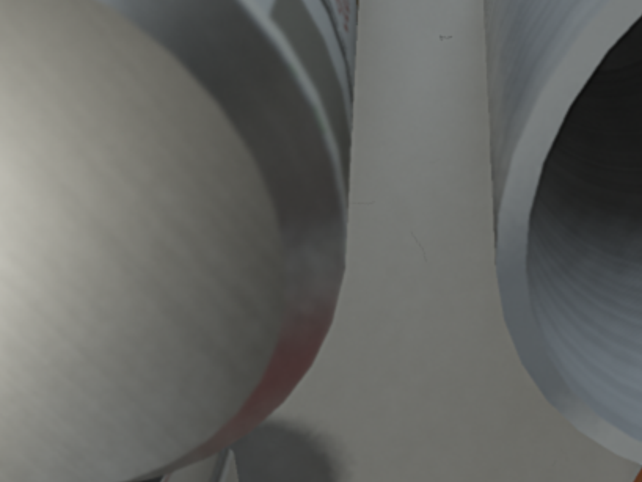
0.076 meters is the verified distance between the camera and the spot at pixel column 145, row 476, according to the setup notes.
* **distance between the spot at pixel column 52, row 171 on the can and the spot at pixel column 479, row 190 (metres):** 0.165
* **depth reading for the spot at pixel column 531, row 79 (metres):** 0.083
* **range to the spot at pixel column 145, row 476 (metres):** 0.076
